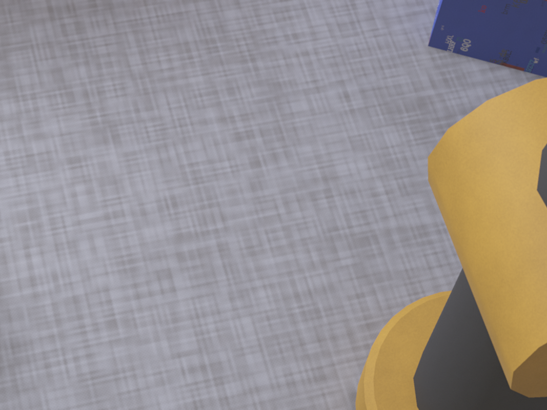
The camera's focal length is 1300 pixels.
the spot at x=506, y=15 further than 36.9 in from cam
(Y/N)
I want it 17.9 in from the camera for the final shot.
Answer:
N
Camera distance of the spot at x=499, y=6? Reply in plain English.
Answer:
The range from the camera to the spot at x=499, y=6 is 28.5 in.
